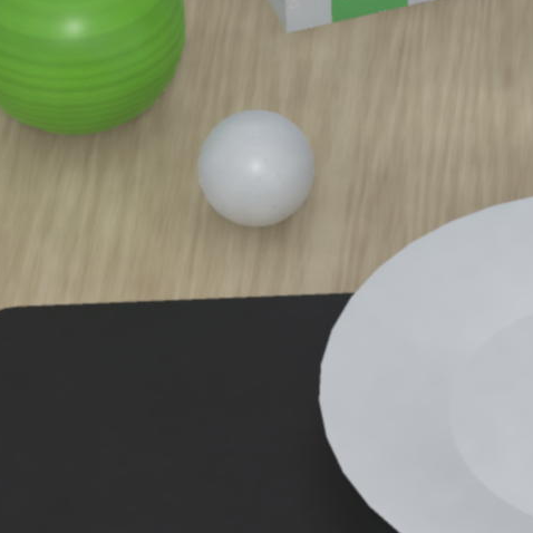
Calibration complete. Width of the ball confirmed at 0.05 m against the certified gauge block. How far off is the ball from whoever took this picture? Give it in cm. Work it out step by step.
True size = 5.0 cm (given)
Endpoints: (199, 168), (313, 168)
Size in pixels = 313 - 199 = 114 px
Focal length ~ 3630 px
Distance = focal length * true size / size in pixels = 3630 * 5.0 / 114 = 159.2 cm
